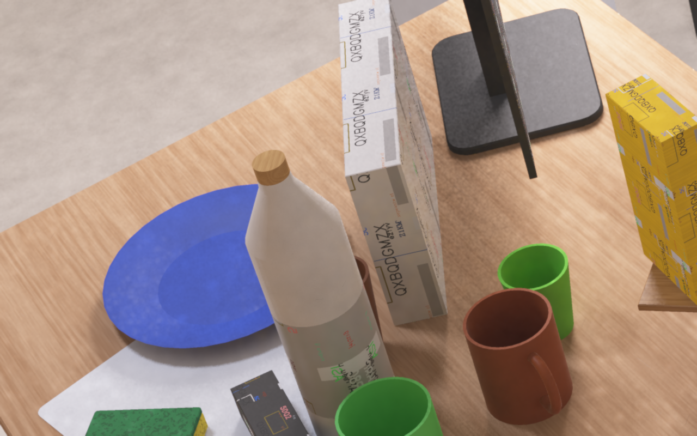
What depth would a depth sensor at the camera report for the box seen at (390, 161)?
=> Approx. 2.28 m
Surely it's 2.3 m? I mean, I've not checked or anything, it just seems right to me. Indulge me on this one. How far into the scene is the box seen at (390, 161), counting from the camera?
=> Approx. 2.28 m
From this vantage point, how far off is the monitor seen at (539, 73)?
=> Approx. 2.64 m
